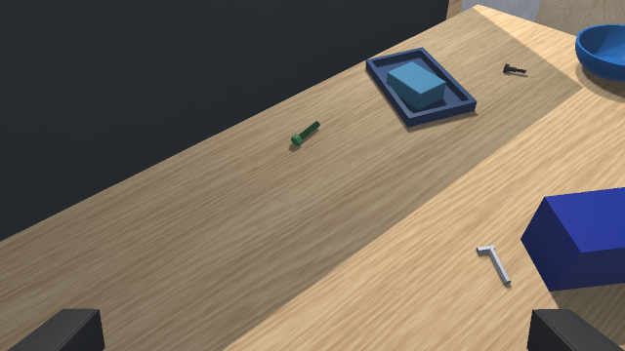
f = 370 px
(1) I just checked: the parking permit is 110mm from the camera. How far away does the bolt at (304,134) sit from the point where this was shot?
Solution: ~450mm.
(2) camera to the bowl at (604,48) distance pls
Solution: ~510mm.
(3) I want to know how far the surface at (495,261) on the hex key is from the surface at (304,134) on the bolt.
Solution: ~246mm.
